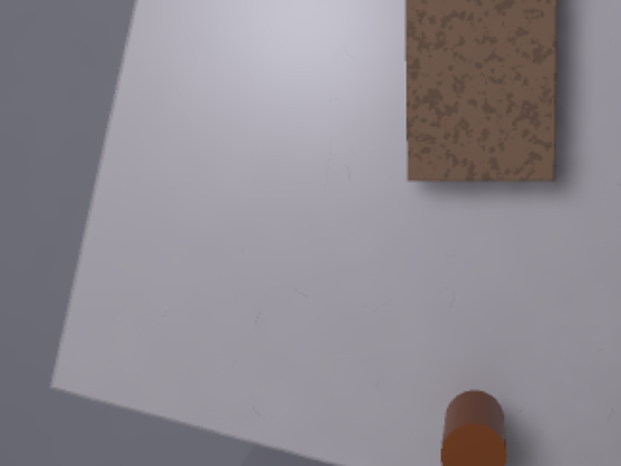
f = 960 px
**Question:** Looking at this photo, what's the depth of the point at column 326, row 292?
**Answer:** about 43.1 cm

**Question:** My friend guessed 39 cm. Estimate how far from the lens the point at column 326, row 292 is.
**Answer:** about 43.1 cm

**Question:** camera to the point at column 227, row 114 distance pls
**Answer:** about 43 cm

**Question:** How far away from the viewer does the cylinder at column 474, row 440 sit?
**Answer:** about 37.8 cm

